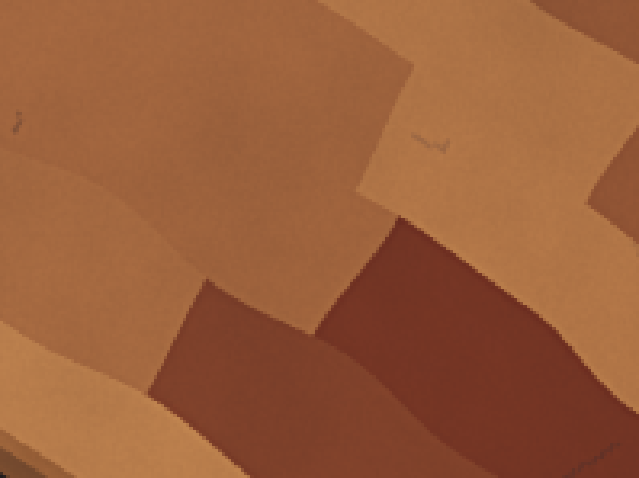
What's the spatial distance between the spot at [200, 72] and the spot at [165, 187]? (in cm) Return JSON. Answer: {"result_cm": 1.9}
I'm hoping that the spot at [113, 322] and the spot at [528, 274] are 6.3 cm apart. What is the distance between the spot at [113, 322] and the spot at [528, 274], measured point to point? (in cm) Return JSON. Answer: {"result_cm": 6.9}
